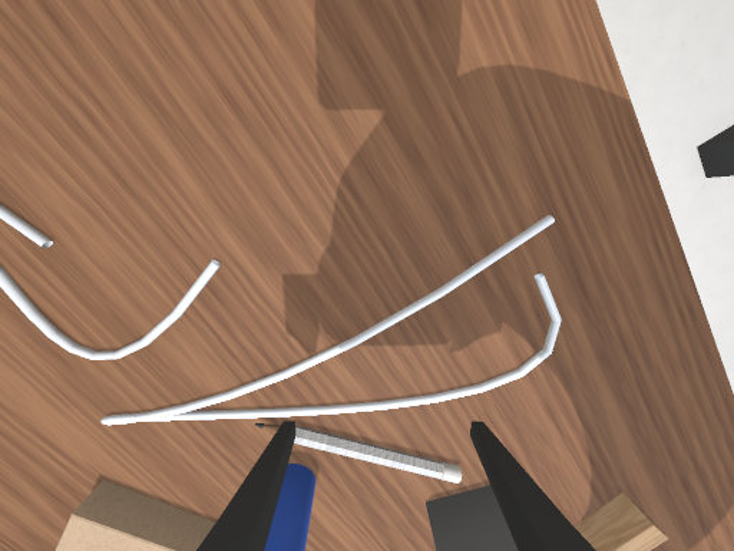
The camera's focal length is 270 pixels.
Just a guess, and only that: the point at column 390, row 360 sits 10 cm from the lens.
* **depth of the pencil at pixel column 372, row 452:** 19 cm.
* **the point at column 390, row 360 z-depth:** 18 cm.
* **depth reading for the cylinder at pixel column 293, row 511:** 17 cm.
